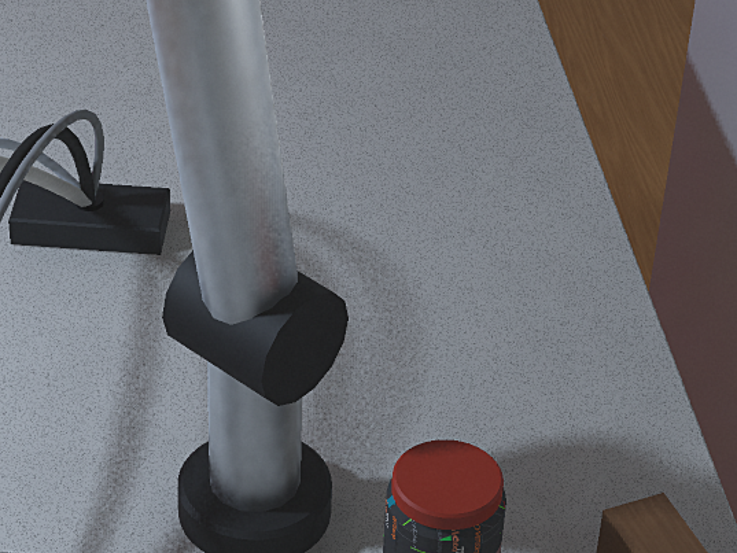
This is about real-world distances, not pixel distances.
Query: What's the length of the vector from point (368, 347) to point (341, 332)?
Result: They're about 0.26 m apart.
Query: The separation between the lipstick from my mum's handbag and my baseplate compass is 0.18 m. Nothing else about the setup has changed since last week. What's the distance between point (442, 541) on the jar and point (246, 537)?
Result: Around 0.17 m.
